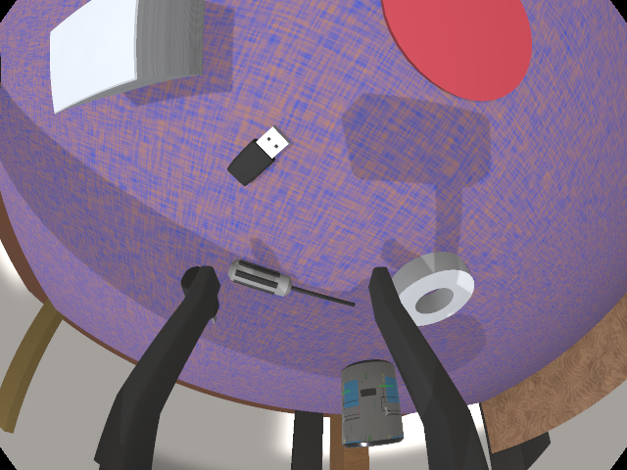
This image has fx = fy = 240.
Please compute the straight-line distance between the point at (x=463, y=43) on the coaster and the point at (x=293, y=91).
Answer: Approximately 9.1 centimeters
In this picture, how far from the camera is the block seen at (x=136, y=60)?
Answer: Approximately 4.5 centimeters
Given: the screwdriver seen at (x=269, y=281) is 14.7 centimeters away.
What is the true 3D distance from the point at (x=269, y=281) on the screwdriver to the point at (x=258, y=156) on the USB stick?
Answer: Approximately 7.9 centimeters
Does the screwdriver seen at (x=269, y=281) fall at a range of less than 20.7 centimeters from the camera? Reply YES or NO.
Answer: YES
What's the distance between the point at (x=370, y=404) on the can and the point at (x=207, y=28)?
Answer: Approximately 32.3 centimeters
